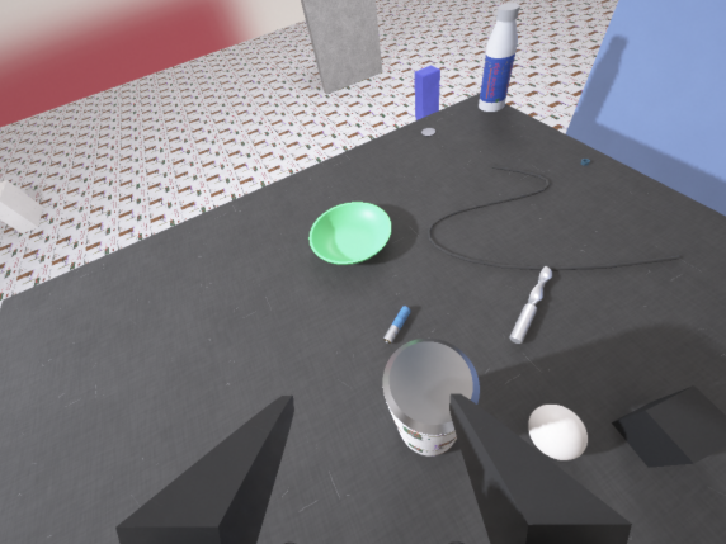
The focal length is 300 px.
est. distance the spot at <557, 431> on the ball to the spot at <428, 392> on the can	13.5 cm
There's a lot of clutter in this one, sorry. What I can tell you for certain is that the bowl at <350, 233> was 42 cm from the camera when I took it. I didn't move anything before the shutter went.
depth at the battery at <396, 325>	32 cm
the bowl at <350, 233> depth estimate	42 cm
